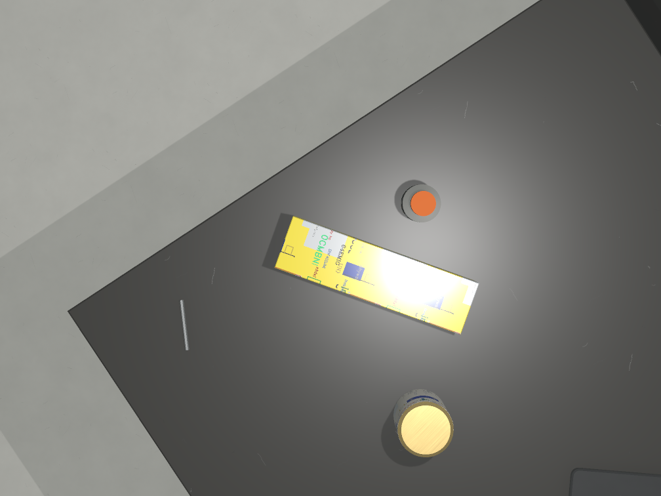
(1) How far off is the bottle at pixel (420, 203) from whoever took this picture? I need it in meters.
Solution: ~1.8 m
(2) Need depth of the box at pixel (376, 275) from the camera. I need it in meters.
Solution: ~1.8 m
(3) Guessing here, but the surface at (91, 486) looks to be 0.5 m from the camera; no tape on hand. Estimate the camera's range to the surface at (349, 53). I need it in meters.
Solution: ~2.6 m
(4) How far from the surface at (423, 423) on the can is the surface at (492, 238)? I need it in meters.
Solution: ~0.3 m
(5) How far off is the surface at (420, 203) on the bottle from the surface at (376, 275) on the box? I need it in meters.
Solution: ~0.1 m
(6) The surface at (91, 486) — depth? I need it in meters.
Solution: ~2.6 m
